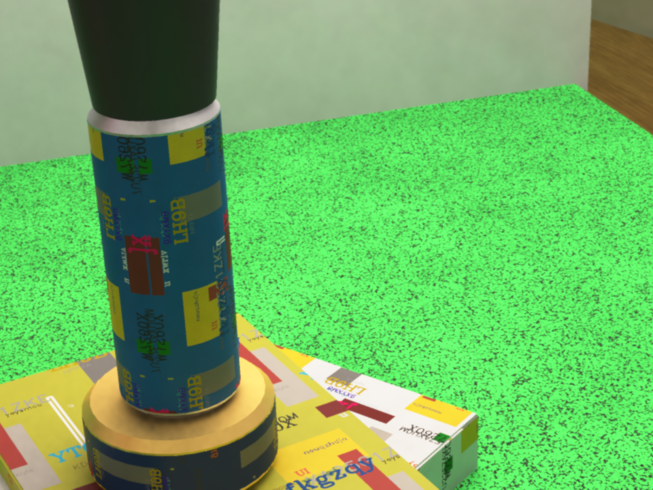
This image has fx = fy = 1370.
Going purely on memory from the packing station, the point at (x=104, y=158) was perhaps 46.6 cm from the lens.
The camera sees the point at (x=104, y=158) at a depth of 53.2 cm.
